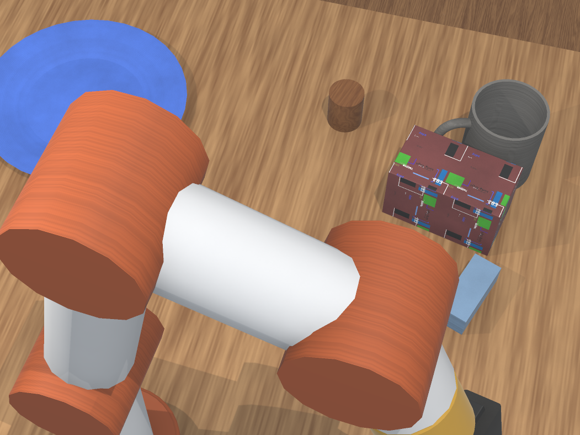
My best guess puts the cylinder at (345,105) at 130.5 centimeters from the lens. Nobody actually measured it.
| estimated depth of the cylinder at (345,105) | 109.7 centimeters |
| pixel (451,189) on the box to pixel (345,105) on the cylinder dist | 16.2 centimeters |
